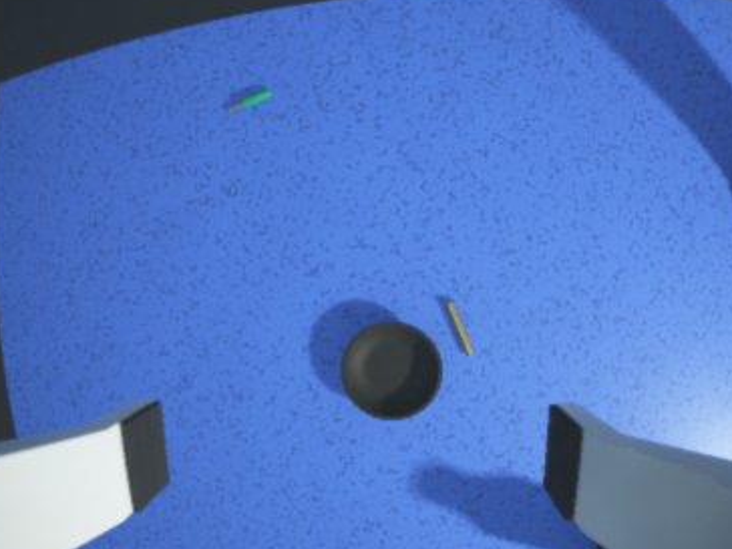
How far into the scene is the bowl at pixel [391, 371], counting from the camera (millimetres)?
Around 403 millimetres

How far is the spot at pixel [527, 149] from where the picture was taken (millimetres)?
Around 396 millimetres

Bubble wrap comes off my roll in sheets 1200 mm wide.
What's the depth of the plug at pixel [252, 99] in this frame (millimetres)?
Around 405 millimetres

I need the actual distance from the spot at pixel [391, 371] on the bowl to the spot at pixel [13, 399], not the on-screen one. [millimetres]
Around 393 millimetres

